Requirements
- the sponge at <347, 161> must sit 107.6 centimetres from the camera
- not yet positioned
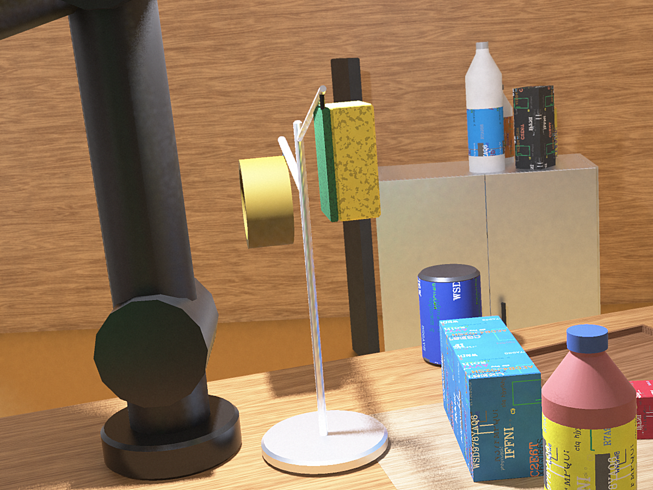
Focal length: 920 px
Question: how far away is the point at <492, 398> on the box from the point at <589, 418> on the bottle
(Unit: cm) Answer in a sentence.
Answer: Going straight from the point at <589, 418> on the bottle to the point at <492, 398> on the box covers 13 centimetres.

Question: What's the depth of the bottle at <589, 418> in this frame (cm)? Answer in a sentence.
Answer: The distance between the lens and the bottle at <589, 418> is 67.2 centimetres.

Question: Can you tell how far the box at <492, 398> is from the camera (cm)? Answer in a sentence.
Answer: The distance from the camera to the box at <492, 398> is 79.2 centimetres.

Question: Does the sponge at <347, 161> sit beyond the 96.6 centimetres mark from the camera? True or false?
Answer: false

